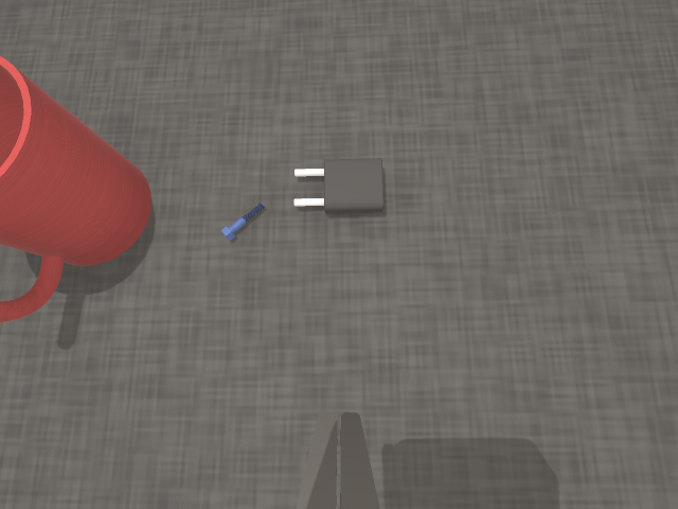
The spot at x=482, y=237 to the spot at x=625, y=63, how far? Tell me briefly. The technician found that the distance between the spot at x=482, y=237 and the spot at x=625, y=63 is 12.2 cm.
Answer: It's 12.2 cm.
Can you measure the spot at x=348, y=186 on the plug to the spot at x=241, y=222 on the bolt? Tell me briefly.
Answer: I get 5.3 cm.
